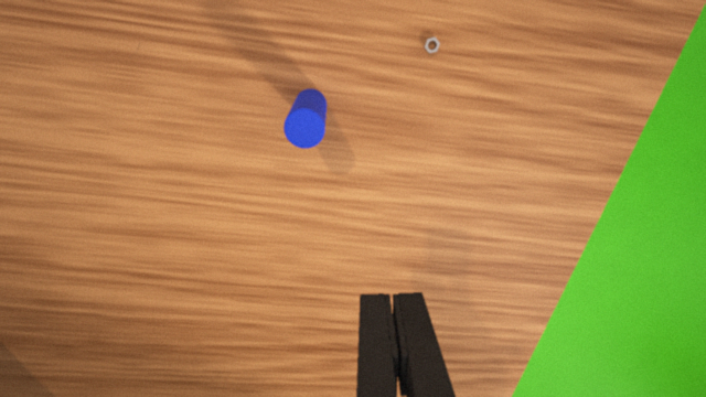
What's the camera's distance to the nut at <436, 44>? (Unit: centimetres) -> 25.8 centimetres.
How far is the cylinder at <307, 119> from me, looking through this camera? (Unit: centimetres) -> 20.8 centimetres.
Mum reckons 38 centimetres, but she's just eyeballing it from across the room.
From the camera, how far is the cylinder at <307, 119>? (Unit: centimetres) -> 20.8 centimetres.
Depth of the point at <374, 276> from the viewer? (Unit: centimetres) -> 35 centimetres.
